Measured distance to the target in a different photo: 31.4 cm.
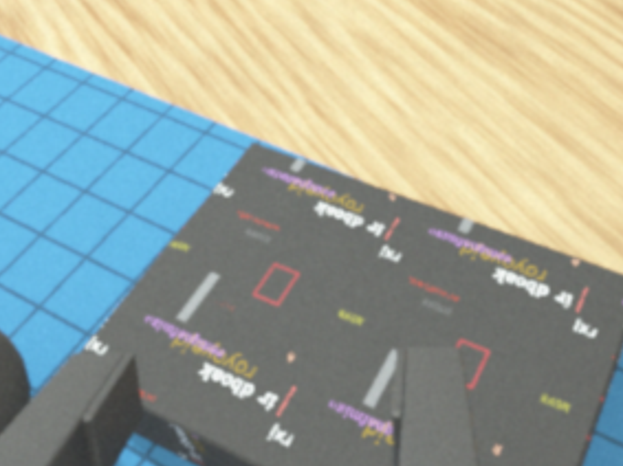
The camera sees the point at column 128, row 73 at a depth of 38.1 cm.
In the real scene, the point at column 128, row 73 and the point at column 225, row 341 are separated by 17.9 cm, point to point.
